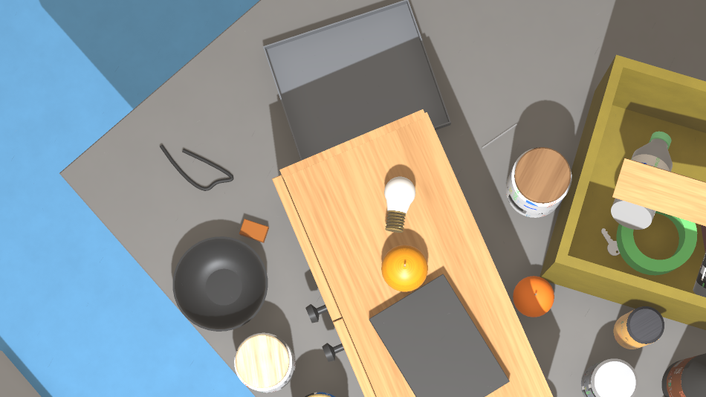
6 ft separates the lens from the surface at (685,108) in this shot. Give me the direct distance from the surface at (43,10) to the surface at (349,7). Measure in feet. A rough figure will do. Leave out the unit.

3

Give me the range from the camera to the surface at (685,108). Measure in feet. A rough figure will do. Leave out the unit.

6

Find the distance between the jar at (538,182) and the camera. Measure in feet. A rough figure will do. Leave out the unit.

6

